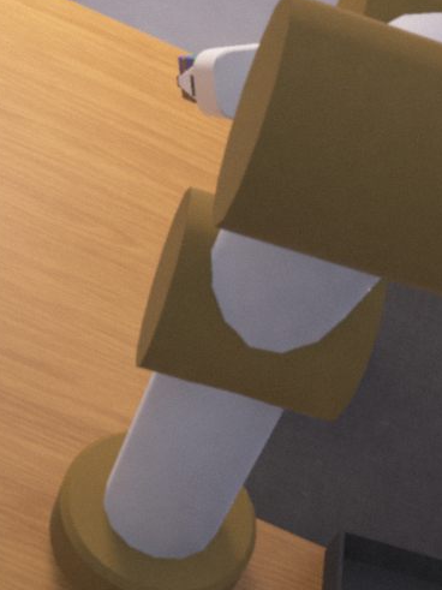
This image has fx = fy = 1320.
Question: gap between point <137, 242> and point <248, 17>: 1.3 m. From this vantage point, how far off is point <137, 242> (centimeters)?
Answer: About 70.5cm.

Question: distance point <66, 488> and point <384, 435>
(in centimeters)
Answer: About 18.6cm.

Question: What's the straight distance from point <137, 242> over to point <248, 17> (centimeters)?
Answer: 130cm.

